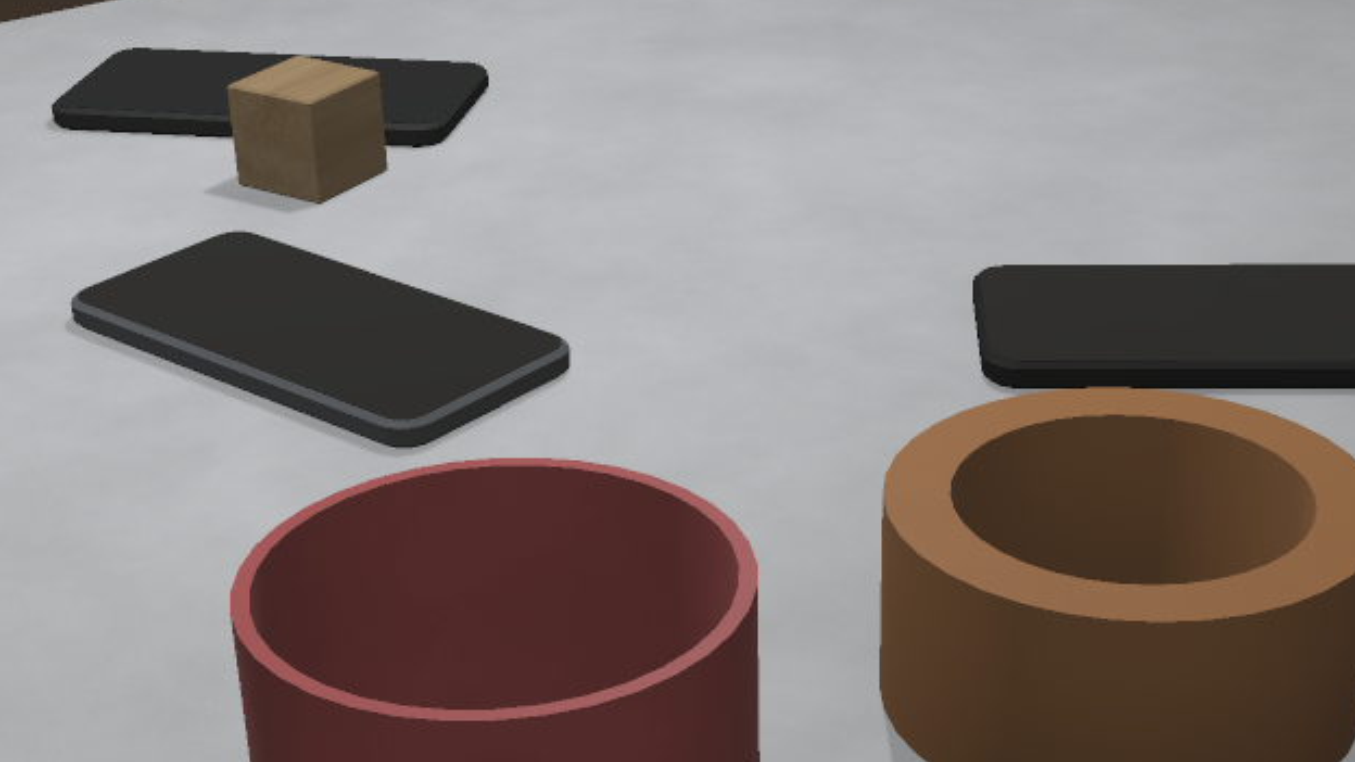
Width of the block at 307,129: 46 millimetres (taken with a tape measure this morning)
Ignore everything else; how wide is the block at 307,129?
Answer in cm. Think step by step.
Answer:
Real size = 4.6 cm (as stated)
No estimate is needed, so the answer is 4.6 cm.
